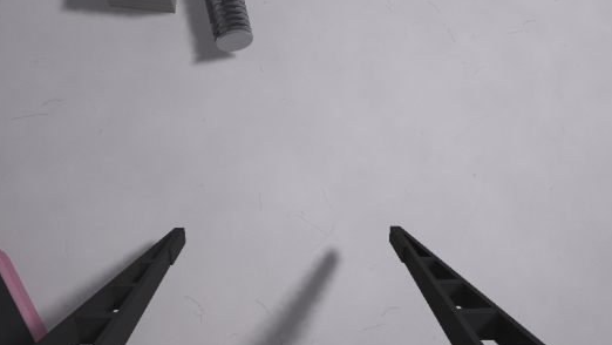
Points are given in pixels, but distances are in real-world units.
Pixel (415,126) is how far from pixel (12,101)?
20.9 centimeters.
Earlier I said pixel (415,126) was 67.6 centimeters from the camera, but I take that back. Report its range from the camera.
19.7 centimeters.
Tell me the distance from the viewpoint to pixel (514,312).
19.3 centimeters.
